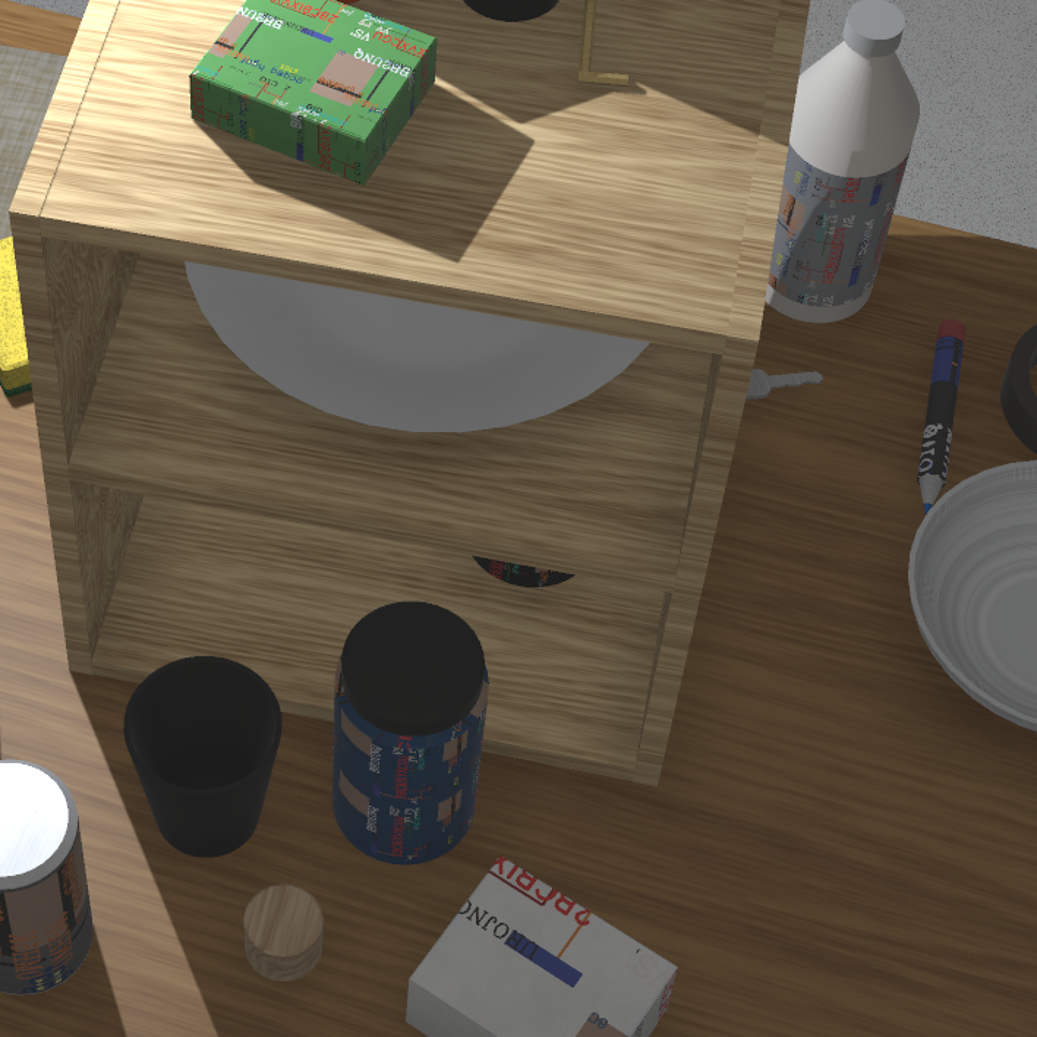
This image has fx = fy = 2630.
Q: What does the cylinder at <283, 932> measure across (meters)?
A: 0.04 m.
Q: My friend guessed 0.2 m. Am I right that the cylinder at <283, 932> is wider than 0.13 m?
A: No.
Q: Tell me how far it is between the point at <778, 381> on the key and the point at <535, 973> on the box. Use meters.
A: 0.42 m.
